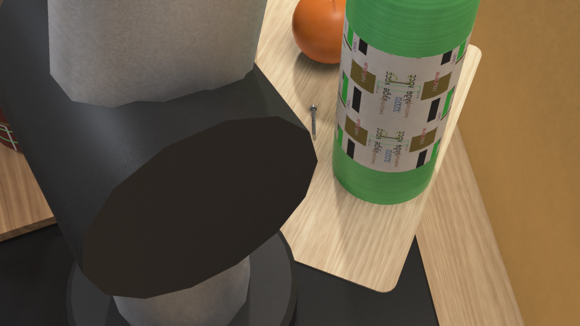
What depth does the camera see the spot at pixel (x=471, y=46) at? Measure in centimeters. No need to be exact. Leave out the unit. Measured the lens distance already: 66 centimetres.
66

